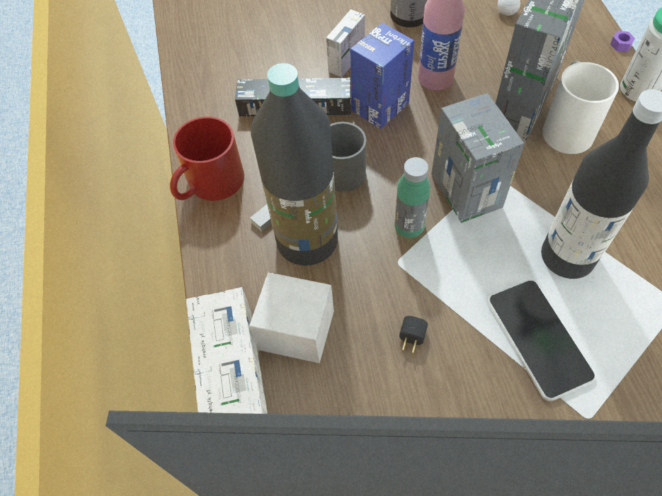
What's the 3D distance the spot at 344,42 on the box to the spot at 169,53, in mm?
approximately 317 mm
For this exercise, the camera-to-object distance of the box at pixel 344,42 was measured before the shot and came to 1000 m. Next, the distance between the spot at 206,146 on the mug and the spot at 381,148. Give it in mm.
approximately 265 mm
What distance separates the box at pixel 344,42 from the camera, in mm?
Roughly 995 mm. The 1000 m figure must have the wrong number or unit.
